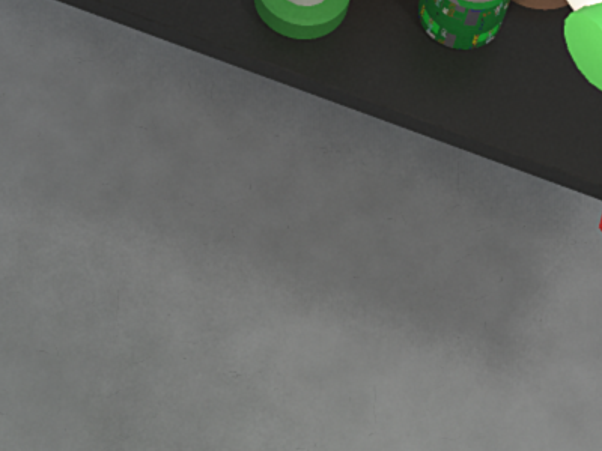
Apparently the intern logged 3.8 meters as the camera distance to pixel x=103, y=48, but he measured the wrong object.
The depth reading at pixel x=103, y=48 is 3.43 meters.
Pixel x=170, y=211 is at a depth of 3.34 meters.
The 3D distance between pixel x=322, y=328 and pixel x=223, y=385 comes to 0.14 meters.
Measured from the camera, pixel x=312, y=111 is 3.43 meters away.
